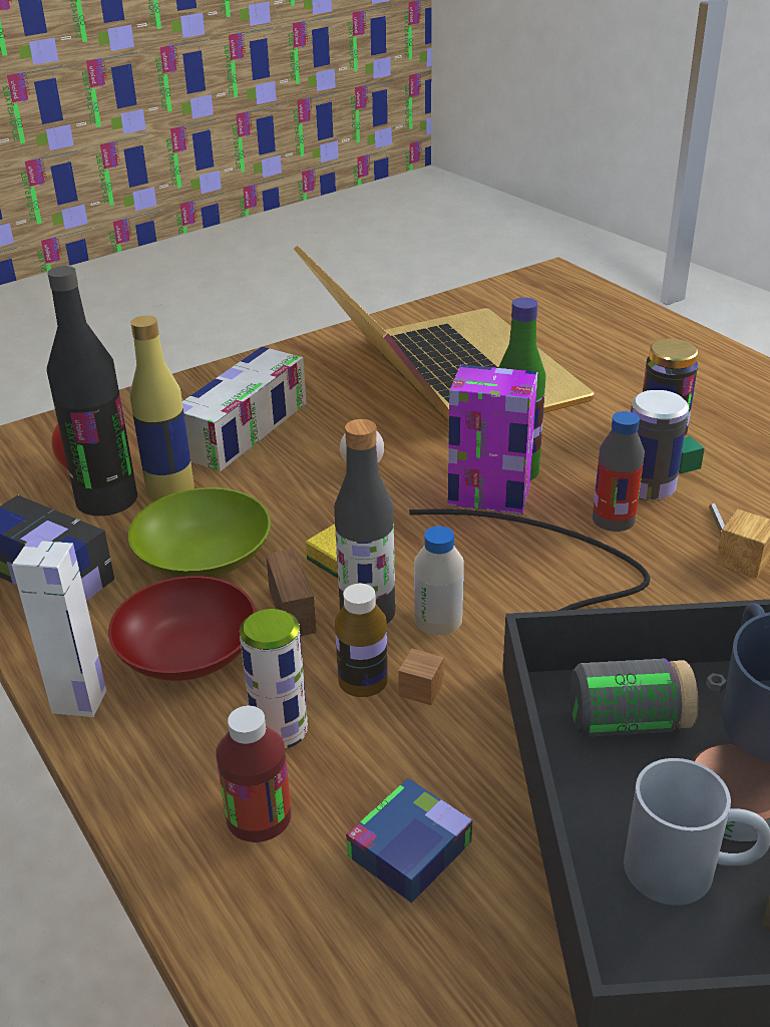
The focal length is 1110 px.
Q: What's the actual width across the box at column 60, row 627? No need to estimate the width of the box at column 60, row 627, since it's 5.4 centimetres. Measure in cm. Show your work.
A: Actual span = 5.4 cm (given)
No estimate is needed, so the answer is 5.4 cm.
